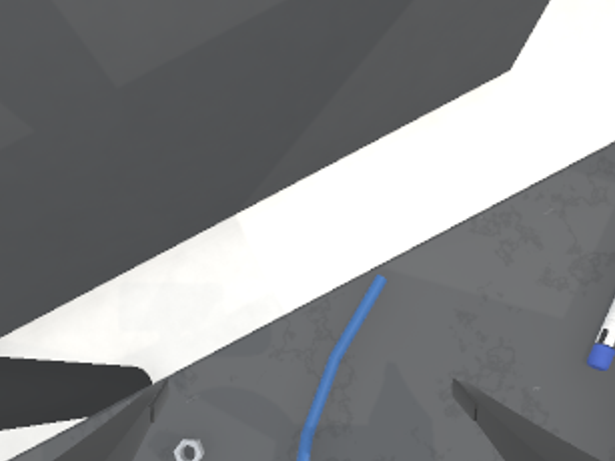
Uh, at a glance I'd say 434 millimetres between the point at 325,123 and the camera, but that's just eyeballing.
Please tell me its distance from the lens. approximately 893 millimetres
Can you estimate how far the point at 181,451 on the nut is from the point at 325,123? approximately 730 millimetres
